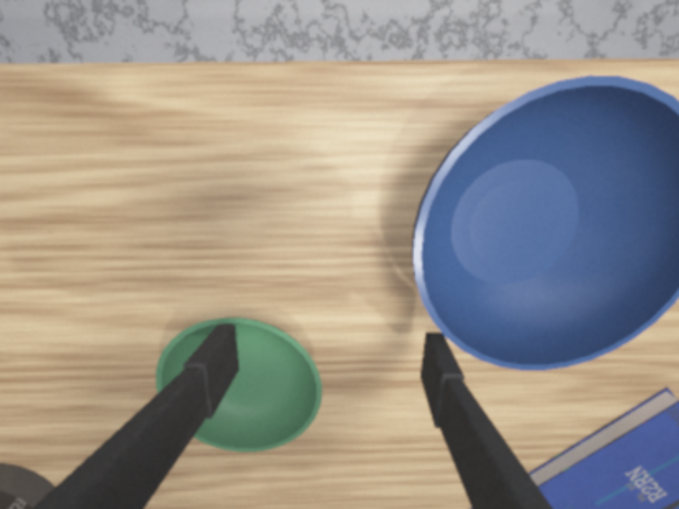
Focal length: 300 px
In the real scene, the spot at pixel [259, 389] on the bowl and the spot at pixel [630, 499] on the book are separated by 26.4 centimeters, point to point.
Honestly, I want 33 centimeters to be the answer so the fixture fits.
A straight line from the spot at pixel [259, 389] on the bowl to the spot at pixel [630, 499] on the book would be 26.4 centimeters long.
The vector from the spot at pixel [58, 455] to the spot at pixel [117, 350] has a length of 10 centimeters.
